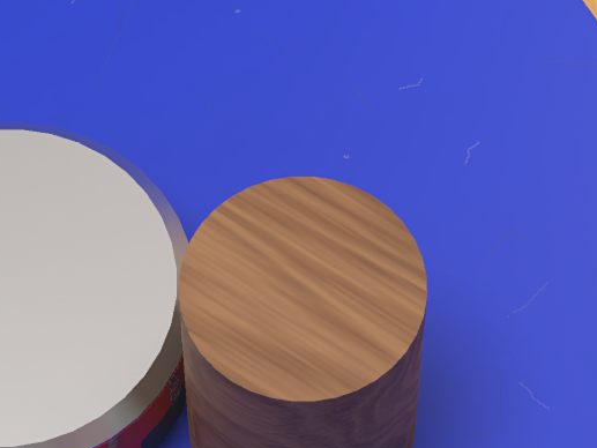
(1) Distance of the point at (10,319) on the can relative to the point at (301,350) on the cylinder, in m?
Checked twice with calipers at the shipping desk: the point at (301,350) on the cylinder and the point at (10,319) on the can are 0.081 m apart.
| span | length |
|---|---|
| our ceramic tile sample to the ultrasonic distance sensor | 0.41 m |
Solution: 0.081 m.
